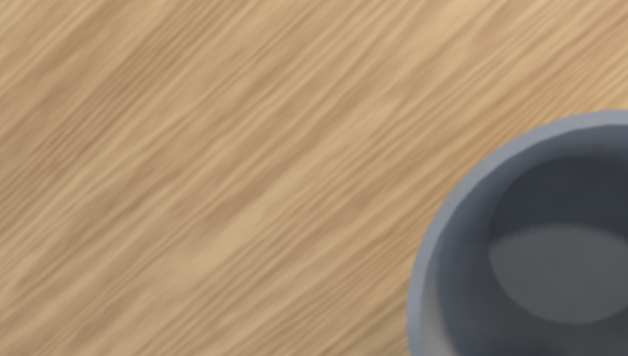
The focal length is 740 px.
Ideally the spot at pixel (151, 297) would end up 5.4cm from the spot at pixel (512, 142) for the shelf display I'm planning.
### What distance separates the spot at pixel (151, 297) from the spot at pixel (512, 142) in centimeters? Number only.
17.1

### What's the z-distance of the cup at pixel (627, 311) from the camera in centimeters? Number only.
23

